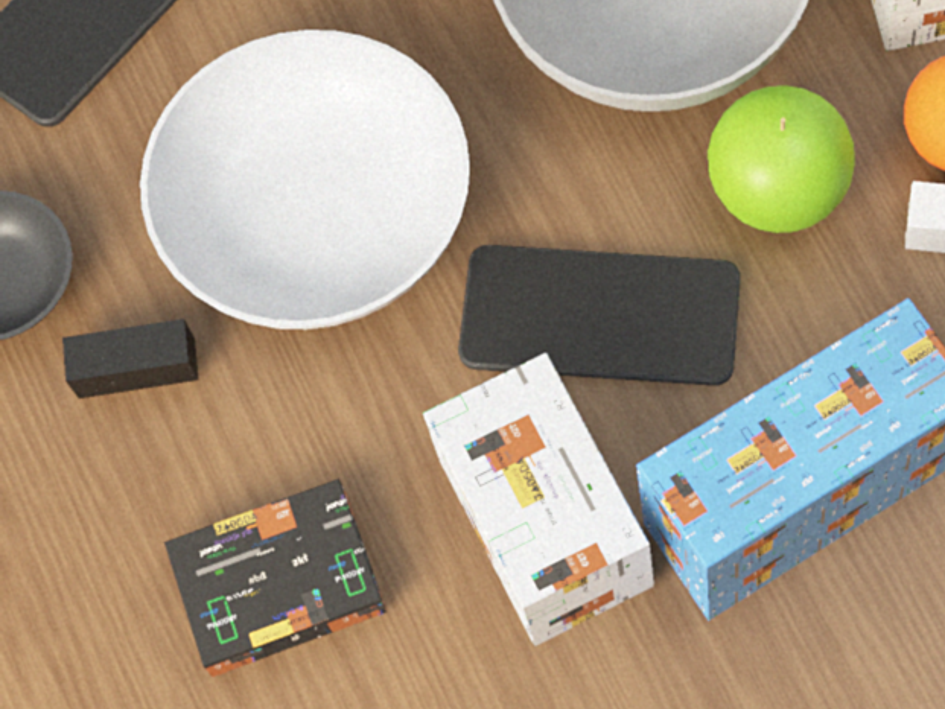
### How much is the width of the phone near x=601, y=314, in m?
0.07

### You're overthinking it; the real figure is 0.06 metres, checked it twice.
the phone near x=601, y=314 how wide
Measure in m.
0.06

